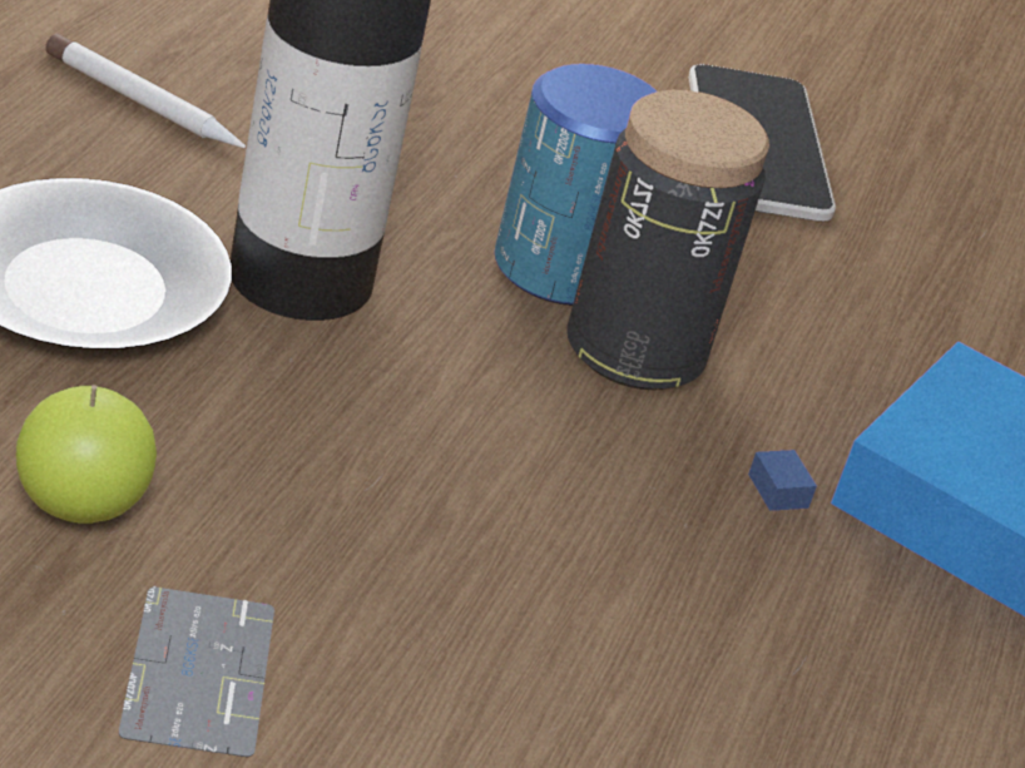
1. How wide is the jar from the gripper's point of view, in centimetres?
7 centimeters
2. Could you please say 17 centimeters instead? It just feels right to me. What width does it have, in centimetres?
7 centimeters
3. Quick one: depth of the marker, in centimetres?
122 centimeters
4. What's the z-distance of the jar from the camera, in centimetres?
104 centimeters
